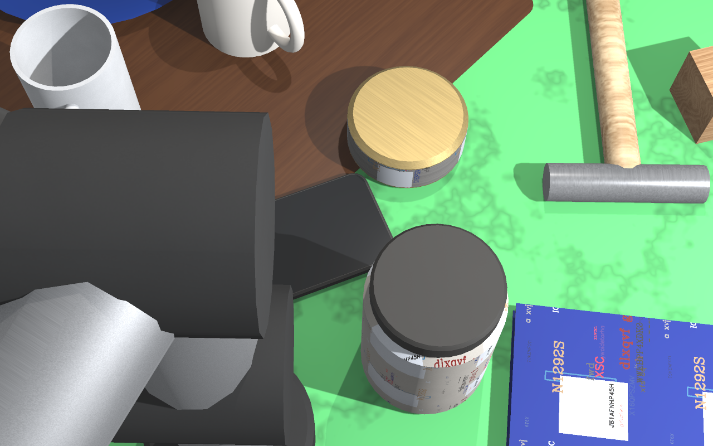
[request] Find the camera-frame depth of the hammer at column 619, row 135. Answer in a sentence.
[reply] The hammer at column 619, row 135 is at a depth of 70.1 centimeters.
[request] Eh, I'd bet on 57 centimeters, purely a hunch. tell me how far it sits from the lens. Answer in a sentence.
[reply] In camera coordinates, the hammer at column 619, row 135 has a depth of 70.1 centimeters.
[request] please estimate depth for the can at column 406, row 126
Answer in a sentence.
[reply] In camera coordinates, the can at column 406, row 126 has a depth of 69.1 centimeters.
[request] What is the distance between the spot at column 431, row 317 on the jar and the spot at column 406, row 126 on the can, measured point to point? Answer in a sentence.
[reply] The segment joining the spot at column 431, row 317 on the jar and the spot at column 406, row 126 on the can has a length of 19.3 centimeters.
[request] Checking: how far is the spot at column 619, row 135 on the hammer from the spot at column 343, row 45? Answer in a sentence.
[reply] In the real scene, the spot at column 619, row 135 on the hammer and the spot at column 343, row 45 are separated by 21.7 centimeters, point to point.
